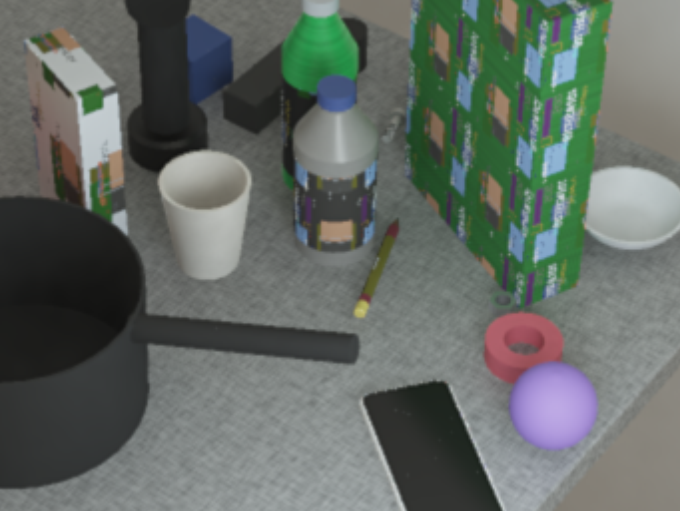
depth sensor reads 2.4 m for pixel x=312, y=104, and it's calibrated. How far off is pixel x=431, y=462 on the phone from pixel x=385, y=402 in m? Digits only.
0.09
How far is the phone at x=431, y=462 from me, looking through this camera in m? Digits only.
2.19
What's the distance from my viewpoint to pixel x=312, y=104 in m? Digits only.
2.4
